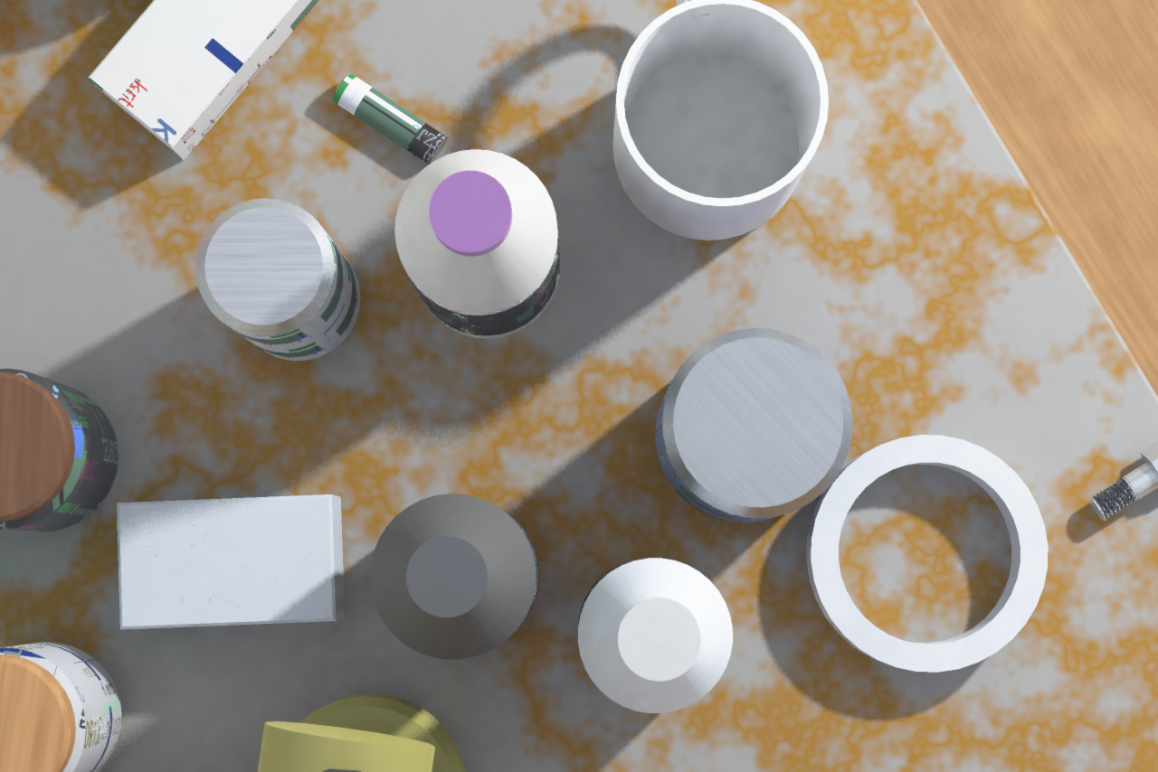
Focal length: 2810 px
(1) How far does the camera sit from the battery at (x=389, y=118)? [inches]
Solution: 46.9 in
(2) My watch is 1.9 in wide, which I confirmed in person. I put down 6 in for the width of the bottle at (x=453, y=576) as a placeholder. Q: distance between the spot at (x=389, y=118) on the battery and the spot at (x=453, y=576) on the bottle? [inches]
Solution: 9.6 in
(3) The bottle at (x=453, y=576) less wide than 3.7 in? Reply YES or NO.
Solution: YES
